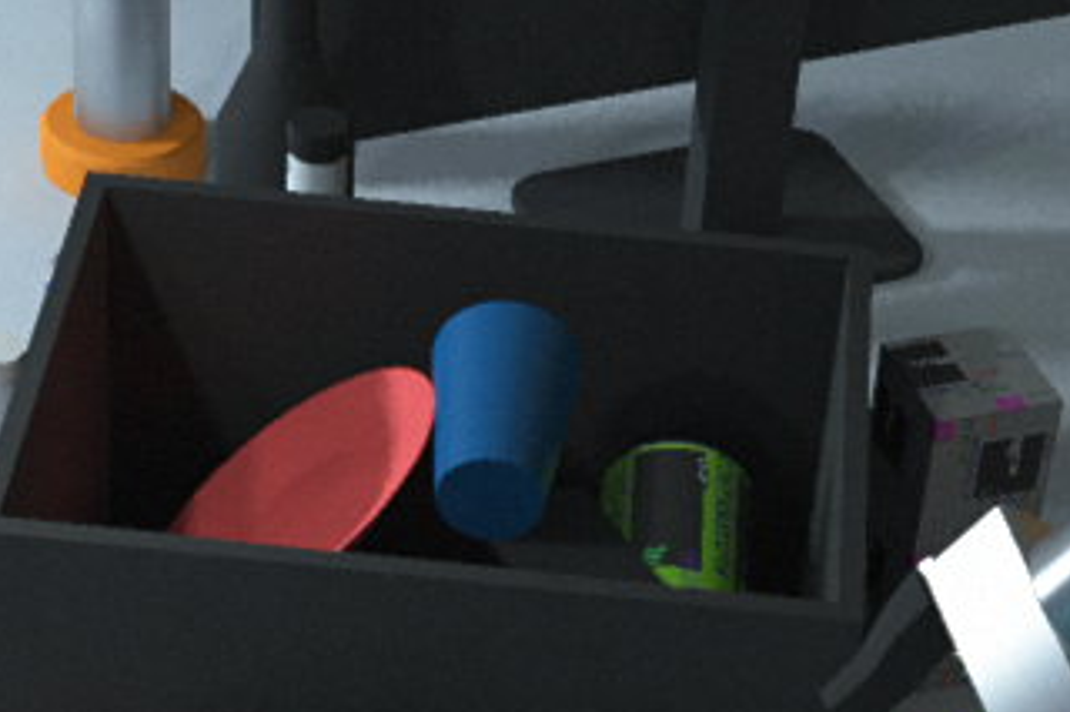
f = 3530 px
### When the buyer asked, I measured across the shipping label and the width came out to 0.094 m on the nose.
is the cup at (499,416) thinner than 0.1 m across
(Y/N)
Y

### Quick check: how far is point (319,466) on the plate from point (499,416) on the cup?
0.15 m

